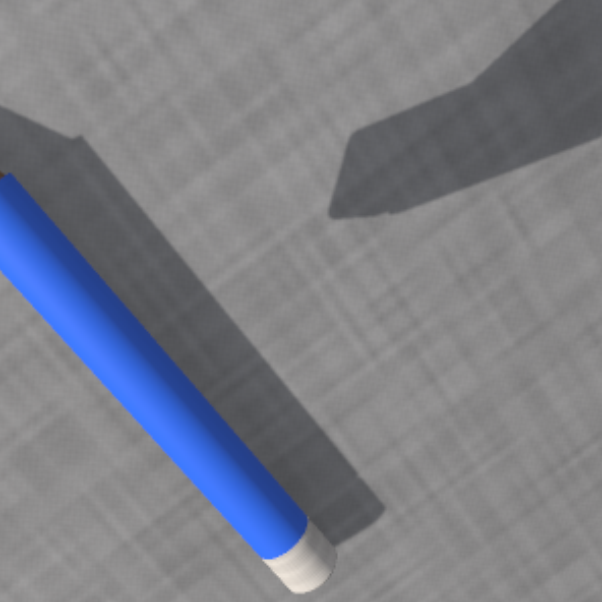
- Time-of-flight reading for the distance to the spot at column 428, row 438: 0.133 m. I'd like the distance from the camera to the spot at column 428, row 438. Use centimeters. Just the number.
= 13.3
